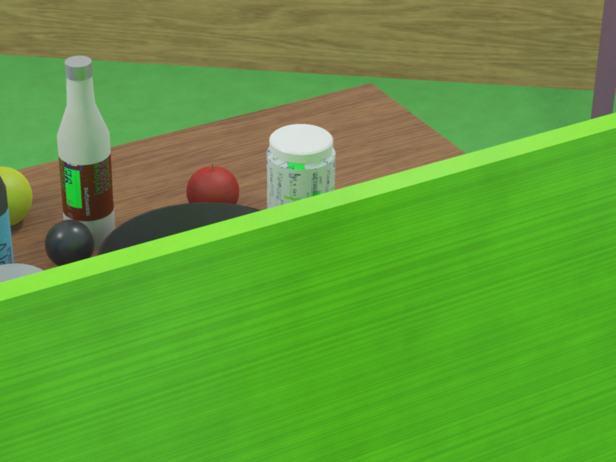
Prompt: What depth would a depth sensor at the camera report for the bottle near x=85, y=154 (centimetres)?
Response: 182.4 centimetres, roughly.

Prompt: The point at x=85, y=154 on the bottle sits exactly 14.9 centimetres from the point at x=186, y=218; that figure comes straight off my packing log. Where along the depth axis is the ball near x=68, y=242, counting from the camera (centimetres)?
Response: It's 182.1 centimetres away.

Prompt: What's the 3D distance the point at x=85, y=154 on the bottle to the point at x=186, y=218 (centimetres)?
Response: 14.9 centimetres

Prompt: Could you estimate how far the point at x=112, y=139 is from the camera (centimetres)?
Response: Depth: 412.5 centimetres.

